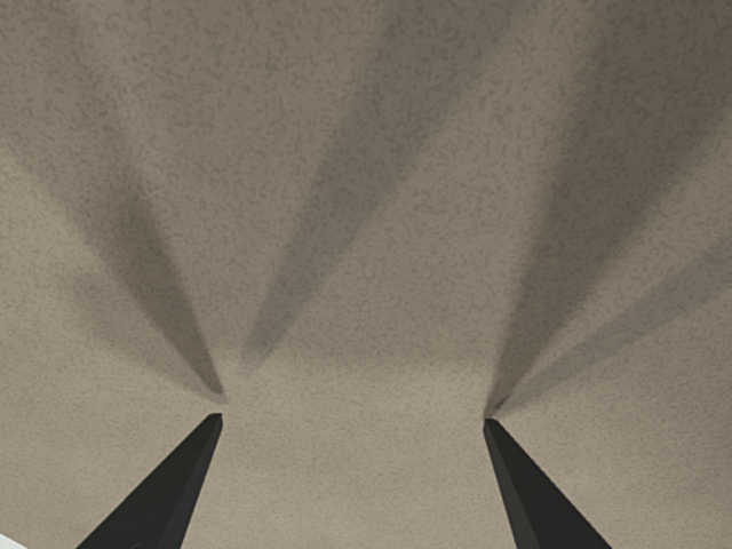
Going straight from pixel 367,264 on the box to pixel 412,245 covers 0.9 centimeters.
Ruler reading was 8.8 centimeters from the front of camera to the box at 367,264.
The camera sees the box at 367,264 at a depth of 8.8 centimeters.
